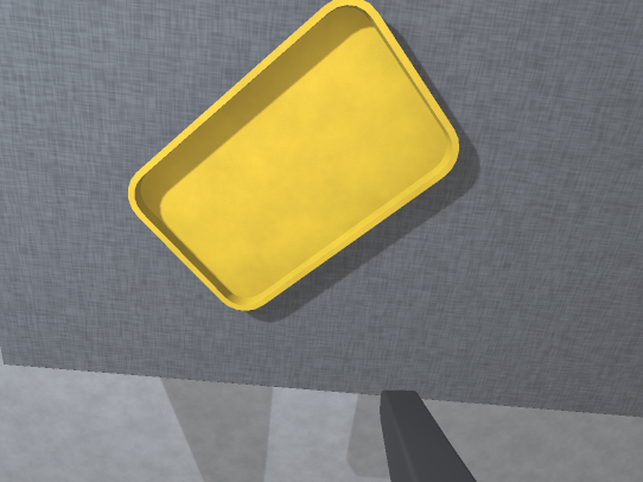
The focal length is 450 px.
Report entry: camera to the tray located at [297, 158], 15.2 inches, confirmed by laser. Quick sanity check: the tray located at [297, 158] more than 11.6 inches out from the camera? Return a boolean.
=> true
